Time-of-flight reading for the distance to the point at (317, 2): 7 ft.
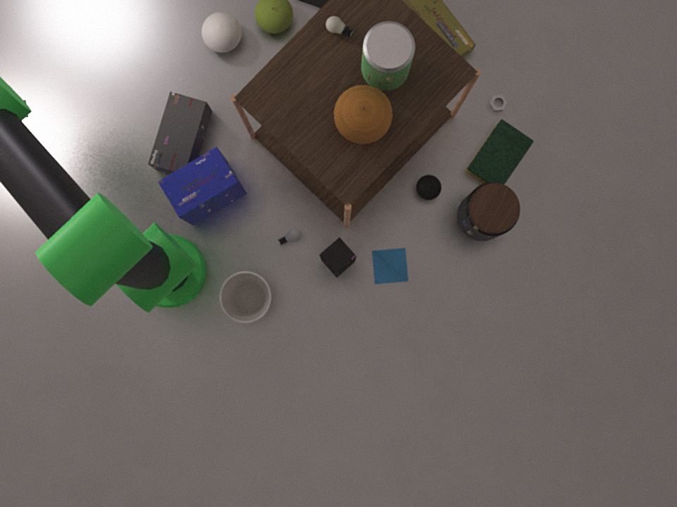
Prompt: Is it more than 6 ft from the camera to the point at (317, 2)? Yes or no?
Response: yes

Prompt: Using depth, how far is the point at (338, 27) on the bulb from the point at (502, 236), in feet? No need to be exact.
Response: 2 ft

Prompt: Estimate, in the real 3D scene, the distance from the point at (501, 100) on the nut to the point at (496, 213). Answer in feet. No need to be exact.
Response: 1 ft

